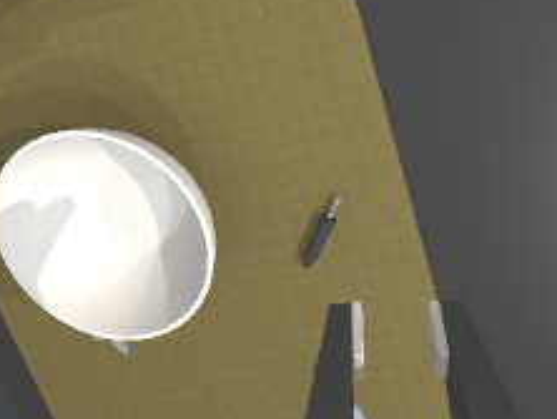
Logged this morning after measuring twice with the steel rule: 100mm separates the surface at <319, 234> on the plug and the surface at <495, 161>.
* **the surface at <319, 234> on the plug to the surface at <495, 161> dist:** 100mm
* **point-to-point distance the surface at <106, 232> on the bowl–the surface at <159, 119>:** 81mm
